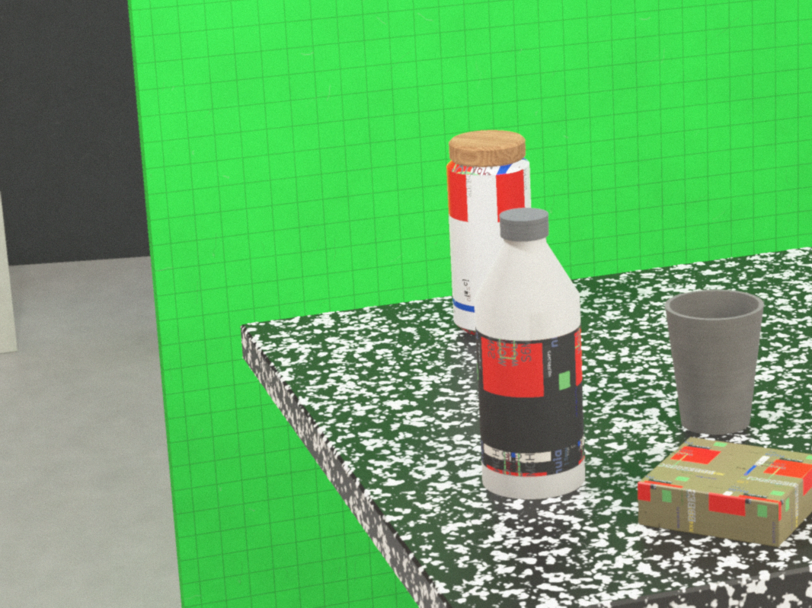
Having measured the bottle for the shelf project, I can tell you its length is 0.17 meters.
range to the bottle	1.35 meters
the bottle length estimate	0.17 meters
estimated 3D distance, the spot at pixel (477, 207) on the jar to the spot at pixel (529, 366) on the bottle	0.3 meters
